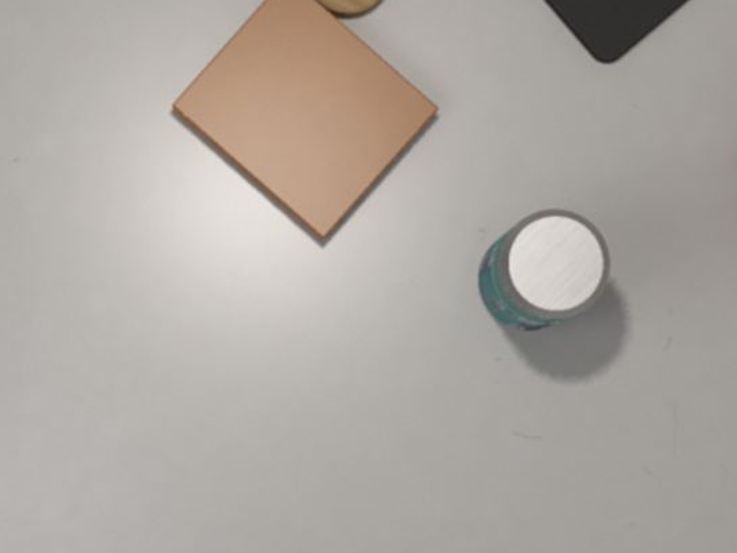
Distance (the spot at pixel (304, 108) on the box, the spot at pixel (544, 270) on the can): 0.18 m
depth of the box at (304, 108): 1.6 m
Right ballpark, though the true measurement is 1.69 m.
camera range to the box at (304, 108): 1.69 m
